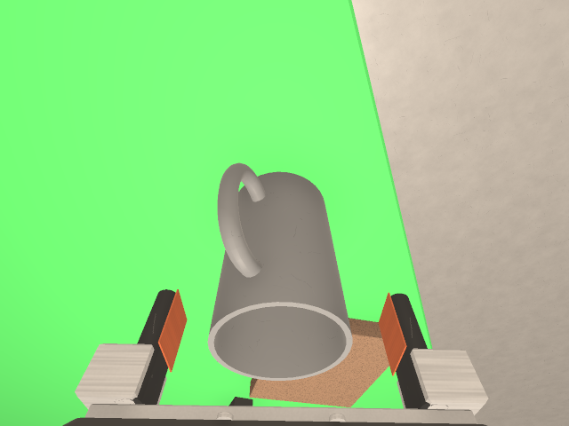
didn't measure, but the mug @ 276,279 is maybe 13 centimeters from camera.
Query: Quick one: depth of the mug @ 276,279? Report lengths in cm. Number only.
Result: 14.6
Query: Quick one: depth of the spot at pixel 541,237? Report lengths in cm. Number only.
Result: 118.8
